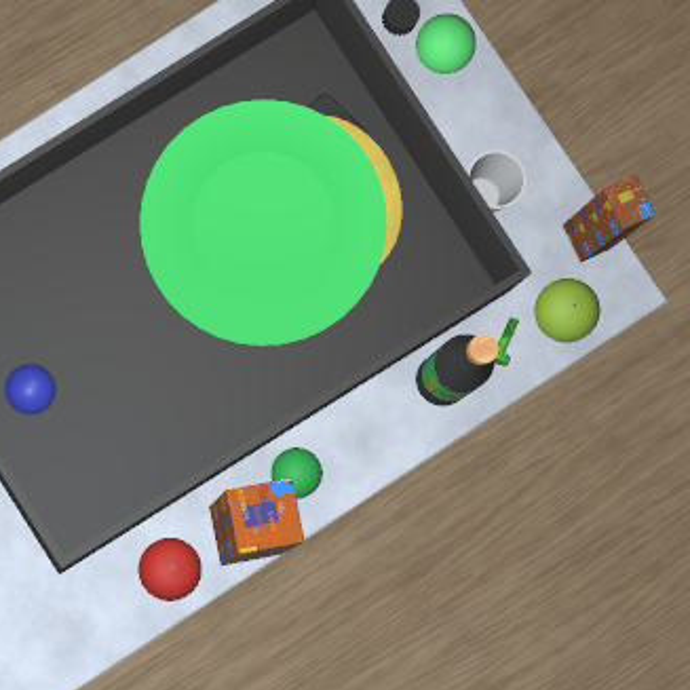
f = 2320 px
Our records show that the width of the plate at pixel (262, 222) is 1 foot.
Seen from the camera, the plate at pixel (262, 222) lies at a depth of 10 feet.
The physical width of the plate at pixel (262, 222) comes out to 1 foot.
